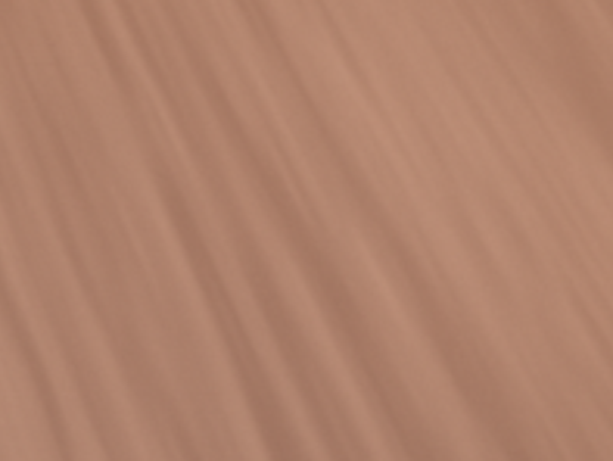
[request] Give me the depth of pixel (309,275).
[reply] About 18.5 centimetres
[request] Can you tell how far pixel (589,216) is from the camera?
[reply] About 19.2 centimetres
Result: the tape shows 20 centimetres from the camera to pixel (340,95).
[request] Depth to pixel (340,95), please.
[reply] 20 centimetres
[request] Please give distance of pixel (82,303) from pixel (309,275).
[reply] About 2.5 centimetres
